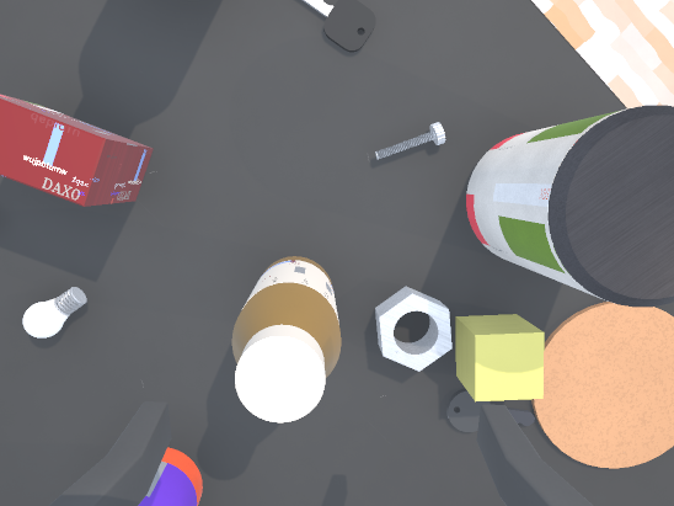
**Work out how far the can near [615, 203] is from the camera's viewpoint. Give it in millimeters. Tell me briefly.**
It's about 182 mm away.

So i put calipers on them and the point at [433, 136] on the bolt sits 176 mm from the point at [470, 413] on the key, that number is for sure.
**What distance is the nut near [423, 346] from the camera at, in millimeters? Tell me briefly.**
The depth is 309 mm.

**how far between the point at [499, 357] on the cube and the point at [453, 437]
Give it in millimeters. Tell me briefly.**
Straight line: 79 mm.

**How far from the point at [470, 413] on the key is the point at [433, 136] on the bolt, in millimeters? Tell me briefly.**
It comes to 176 mm.

